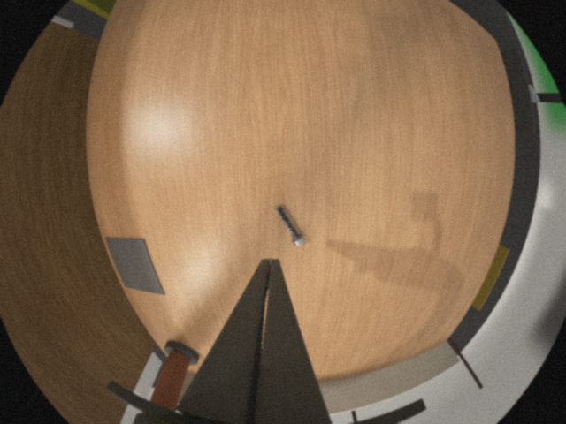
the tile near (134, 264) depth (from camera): 24.1 cm.
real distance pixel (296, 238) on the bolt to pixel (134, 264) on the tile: 27.6 cm.
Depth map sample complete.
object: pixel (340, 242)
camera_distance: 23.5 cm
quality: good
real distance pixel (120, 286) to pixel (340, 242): 62.5 cm.
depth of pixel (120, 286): 38.9 cm.
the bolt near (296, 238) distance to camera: 21.9 cm.
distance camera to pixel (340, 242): 23.5 cm.
